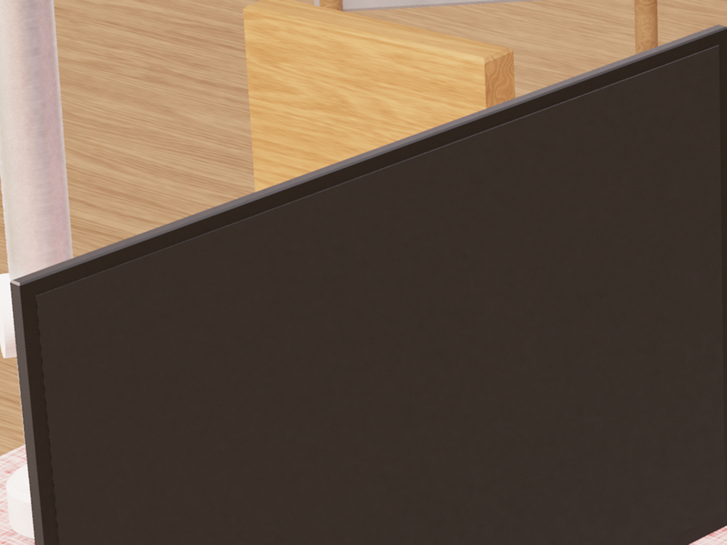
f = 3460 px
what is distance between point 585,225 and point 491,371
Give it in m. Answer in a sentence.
Going straight from point 585,225 to point 491,371 covers 0.1 meters.
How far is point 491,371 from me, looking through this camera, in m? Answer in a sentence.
The distance from the camera to point 491,371 is 1.92 meters.
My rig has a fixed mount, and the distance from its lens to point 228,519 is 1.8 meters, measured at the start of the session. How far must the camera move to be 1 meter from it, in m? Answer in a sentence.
That would be 0.8 meters.
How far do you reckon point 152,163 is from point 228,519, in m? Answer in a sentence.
Point 152,163 and point 228,519 are 3.79 meters apart.
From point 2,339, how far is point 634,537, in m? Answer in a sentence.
Measured in 3D, the distance from point 2,339 to point 634,537 is 0.52 meters.
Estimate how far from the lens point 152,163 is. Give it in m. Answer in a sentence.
Point 152,163 sits 5.56 meters from the camera.
